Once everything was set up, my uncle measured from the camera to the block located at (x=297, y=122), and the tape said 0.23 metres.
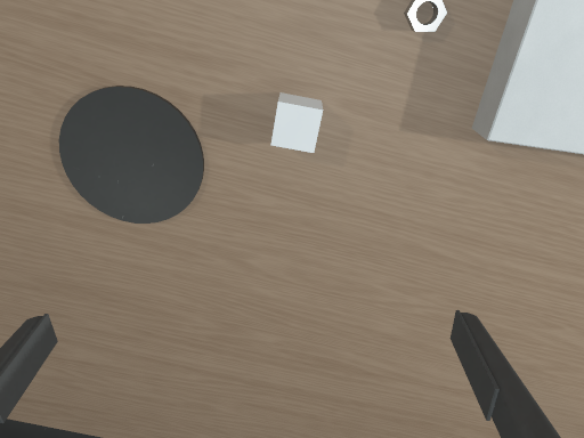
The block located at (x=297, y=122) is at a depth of 0.23 metres.
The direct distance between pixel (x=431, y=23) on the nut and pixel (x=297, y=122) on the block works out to 0.083 metres.
